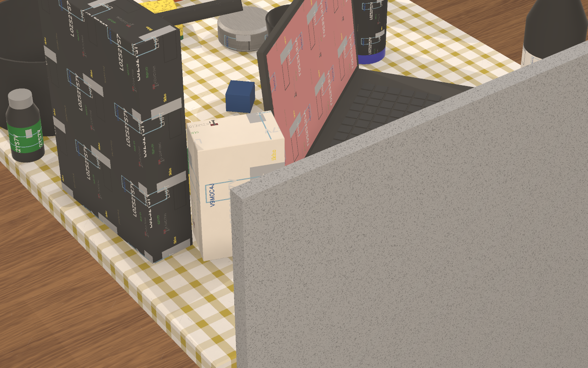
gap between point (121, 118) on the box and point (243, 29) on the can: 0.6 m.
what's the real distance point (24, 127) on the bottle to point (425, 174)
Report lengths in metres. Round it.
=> 0.7
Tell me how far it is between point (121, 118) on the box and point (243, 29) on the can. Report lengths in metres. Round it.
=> 0.6
